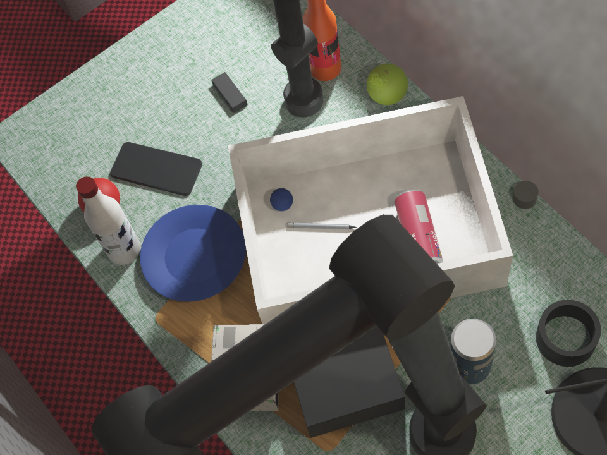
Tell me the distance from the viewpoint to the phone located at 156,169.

Roughly 182.2cm.

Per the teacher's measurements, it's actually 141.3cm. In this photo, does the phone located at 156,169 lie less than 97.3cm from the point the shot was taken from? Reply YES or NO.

NO.

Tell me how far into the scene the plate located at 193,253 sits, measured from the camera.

Roughly 135.1cm.

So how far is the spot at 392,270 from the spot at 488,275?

Roughly 59.6cm.

